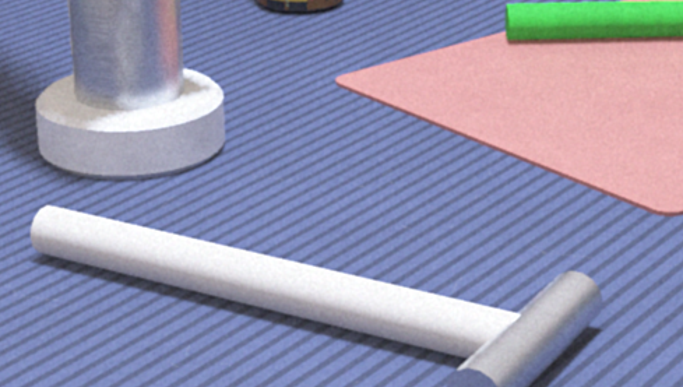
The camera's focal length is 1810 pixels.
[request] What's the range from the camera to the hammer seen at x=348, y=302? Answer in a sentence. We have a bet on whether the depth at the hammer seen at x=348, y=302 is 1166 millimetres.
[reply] The camera is separated from the hammer seen at x=348, y=302 by 842 millimetres.
